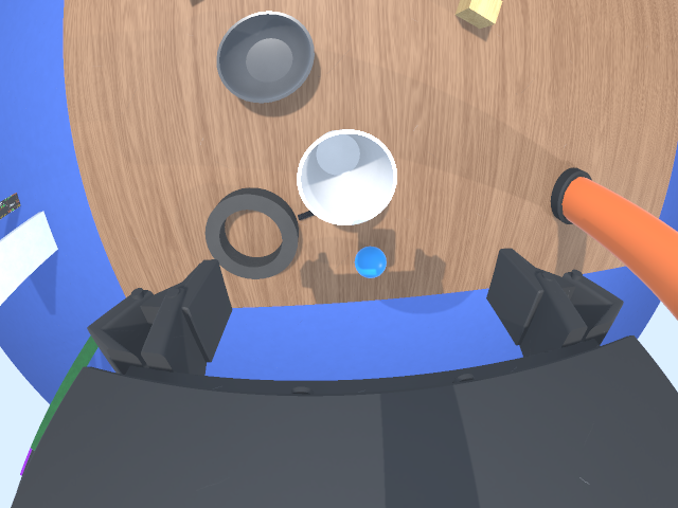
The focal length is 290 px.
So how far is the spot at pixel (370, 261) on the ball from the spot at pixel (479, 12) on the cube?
I'd say 0.313 metres.

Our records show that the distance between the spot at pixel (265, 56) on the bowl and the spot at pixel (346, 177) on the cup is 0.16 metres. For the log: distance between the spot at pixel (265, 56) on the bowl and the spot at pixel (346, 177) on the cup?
Using the given value, 0.16 metres.

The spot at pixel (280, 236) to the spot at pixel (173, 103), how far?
Straight line: 0.21 metres.

